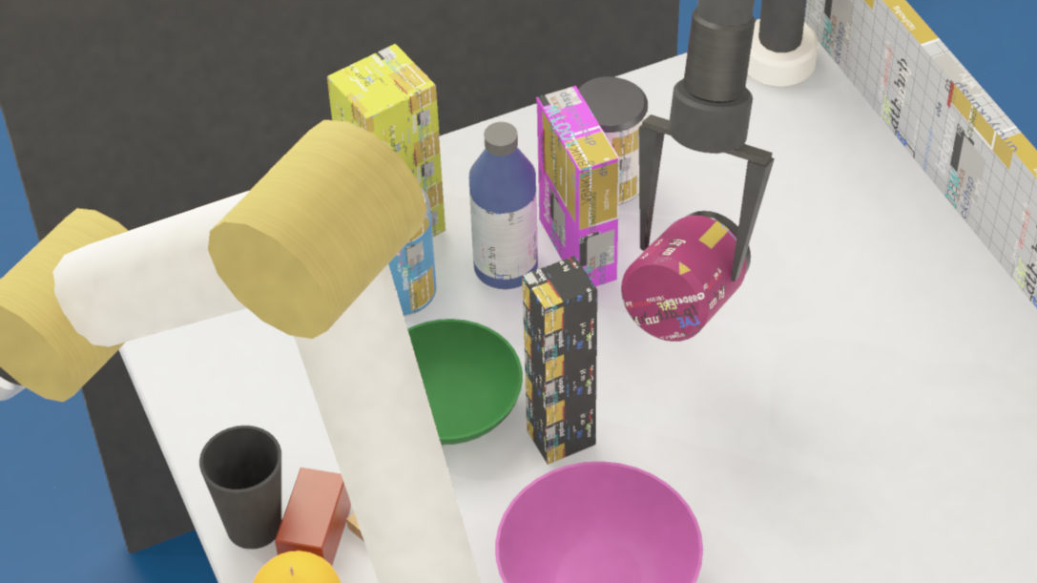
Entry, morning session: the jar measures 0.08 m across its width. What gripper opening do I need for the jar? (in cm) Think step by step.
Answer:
True span = 8.0 cm (as stated)
So the width is 8.0 cm.
